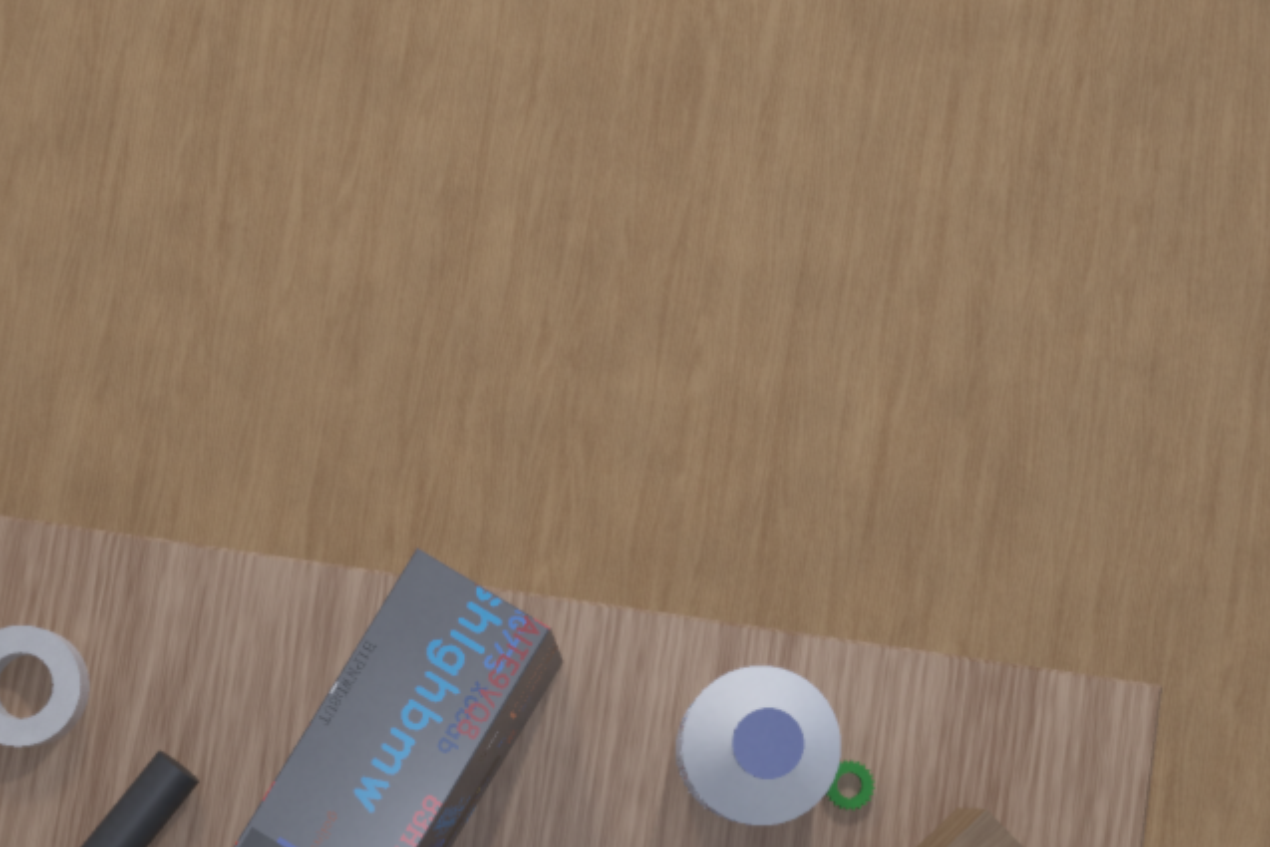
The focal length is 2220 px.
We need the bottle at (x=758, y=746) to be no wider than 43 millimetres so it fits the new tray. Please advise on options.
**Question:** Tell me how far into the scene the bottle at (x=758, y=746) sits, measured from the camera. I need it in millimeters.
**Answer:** 930 millimetres

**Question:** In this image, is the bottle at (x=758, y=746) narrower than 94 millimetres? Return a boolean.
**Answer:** true

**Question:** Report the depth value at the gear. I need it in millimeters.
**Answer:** 1066 millimetres

